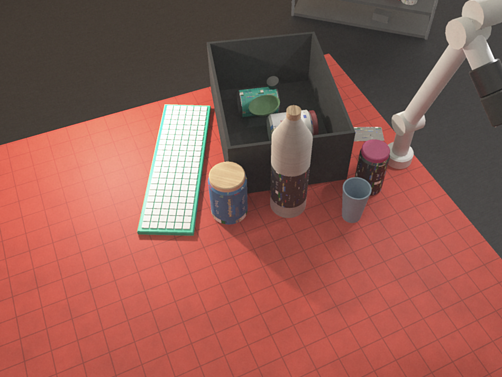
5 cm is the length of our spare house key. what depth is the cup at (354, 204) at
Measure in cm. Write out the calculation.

Actual size ≈ 10.9 cm
Edges: (344, 219), (361, 178)
Apparent size = √((361 − 344)² + (219 − 178)²) = 44 px
Focal length ≈ 550 px
Depth = focal length × actual size / apparent size = 550 × 10.9 / 44 = 136.2 cm
